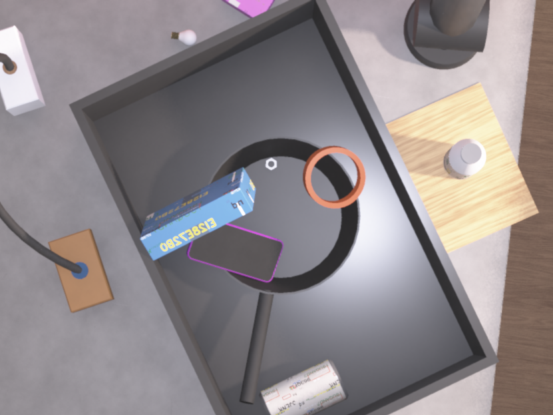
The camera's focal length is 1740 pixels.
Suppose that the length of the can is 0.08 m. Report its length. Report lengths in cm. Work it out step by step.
Real size = 8.0 cm (given)
No estimate is needed, so the answer is 8.0 cm.
